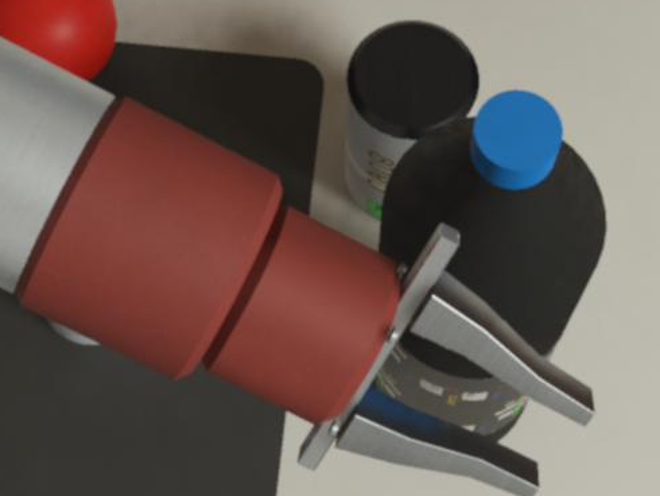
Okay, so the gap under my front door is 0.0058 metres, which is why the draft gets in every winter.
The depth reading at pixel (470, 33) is 0.839 metres.
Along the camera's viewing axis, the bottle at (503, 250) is 0.507 metres out.
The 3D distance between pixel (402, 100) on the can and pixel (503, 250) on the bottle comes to 0.197 metres.
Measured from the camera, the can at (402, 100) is 0.688 metres away.
